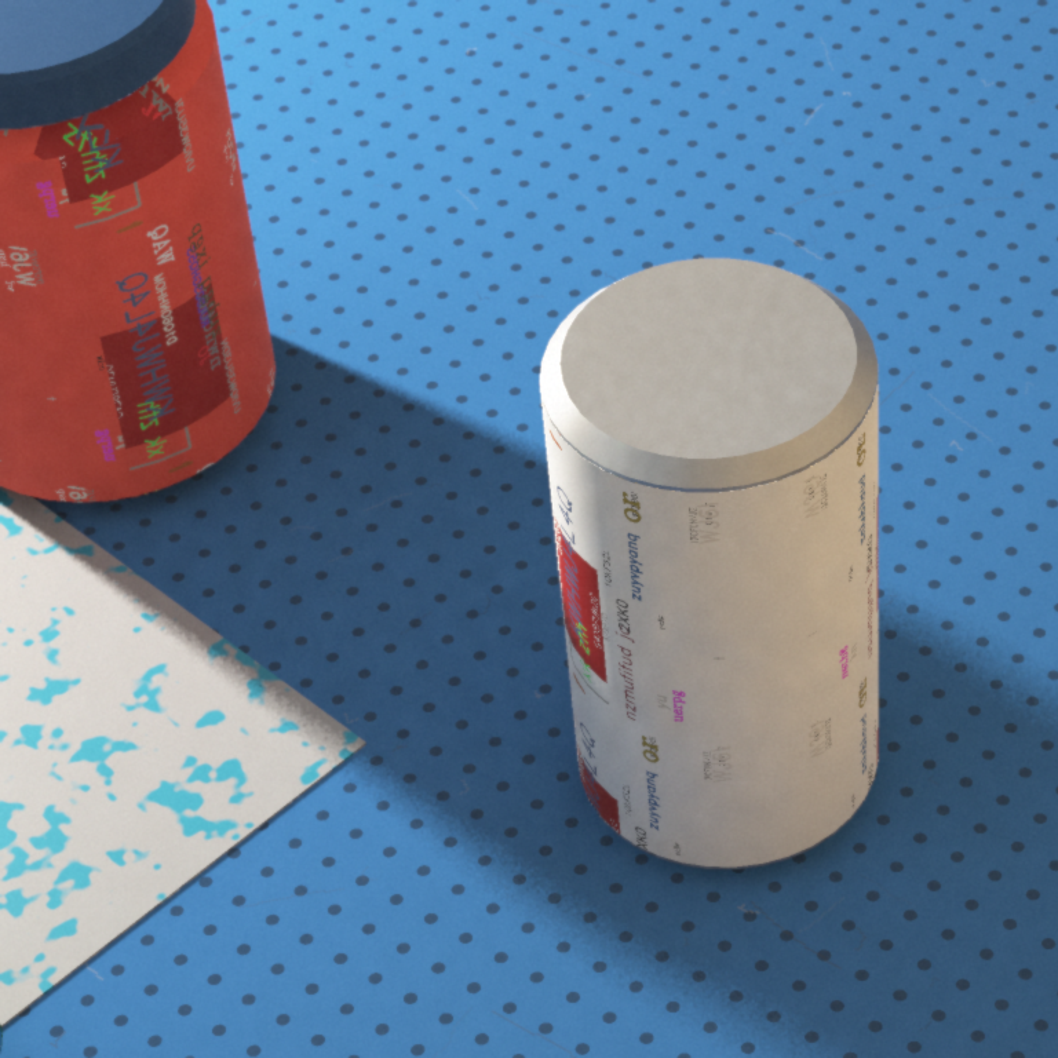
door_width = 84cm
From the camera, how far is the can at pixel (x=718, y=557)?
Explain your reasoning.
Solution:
Real size: about 6.4 cm
Edge pixels: (558, 564), (878, 562)
Size in the image = sqrt((878 - 558)^2 + (564 - 562)^2) = 320 px
Focal length: about 3270 px
Depth = focal length * real size / size in the image = 3270 * 6.4 / 320 = 65.4 cm
